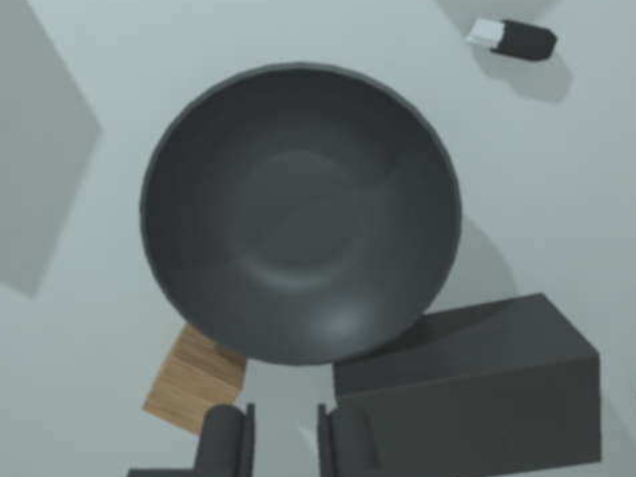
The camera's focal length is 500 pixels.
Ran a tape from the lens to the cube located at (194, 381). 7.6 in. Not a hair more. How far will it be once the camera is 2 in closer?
It works out to 5.6 in.
